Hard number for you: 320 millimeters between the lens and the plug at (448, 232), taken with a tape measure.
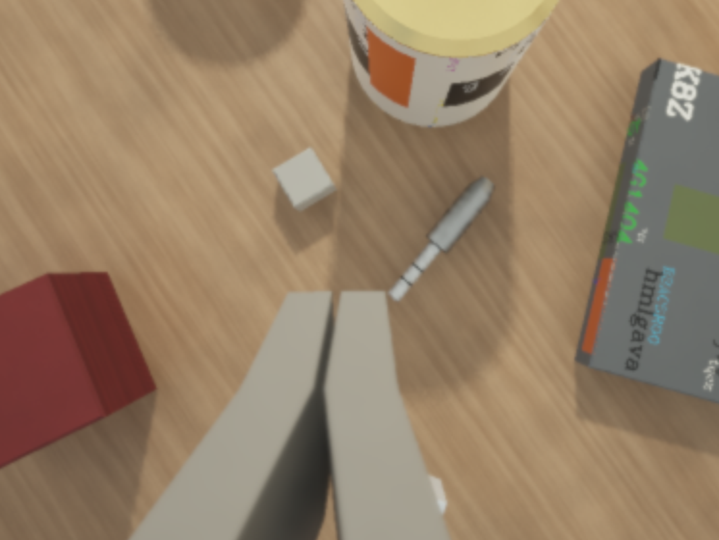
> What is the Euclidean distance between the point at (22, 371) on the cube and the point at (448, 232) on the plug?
186 millimeters
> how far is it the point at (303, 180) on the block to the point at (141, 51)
113 millimeters
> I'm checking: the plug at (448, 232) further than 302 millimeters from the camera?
Yes
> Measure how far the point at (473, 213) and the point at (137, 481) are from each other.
202 millimeters
